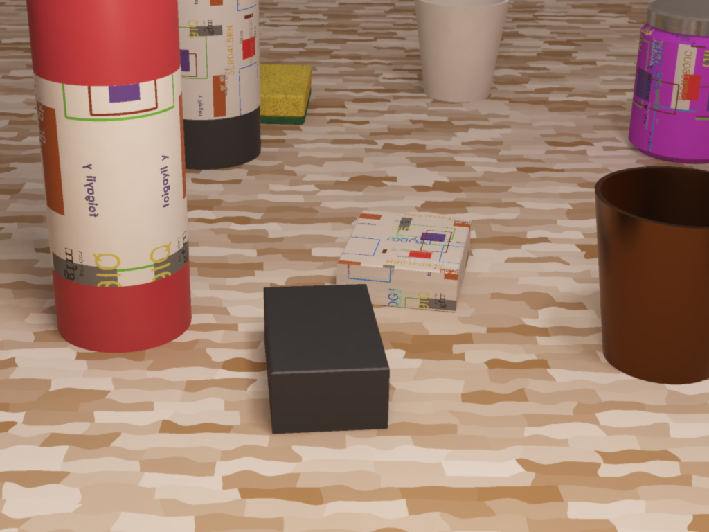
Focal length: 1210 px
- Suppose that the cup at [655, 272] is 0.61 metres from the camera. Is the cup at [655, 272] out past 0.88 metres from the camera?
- no
